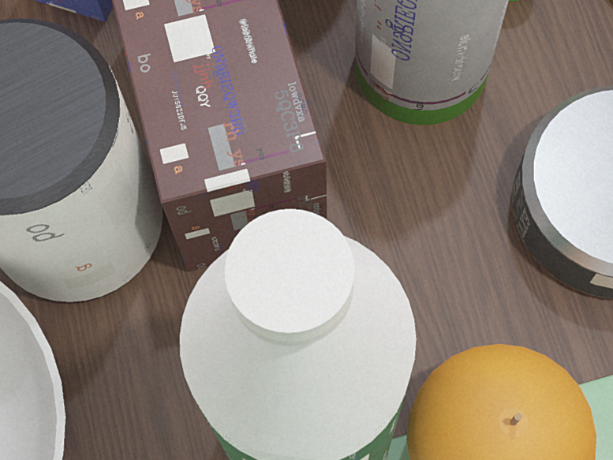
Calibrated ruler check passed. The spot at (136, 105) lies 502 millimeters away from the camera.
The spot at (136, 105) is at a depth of 502 millimeters.
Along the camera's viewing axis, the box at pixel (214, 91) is 413 millimeters out.
